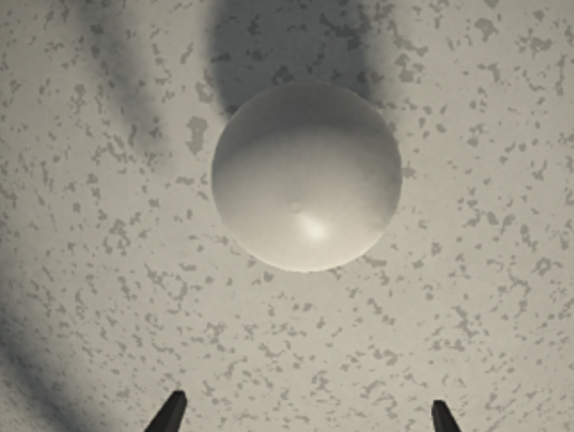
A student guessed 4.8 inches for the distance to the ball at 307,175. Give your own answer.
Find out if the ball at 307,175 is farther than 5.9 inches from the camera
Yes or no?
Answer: No.
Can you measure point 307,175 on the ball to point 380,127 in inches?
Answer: 1.2 inches.
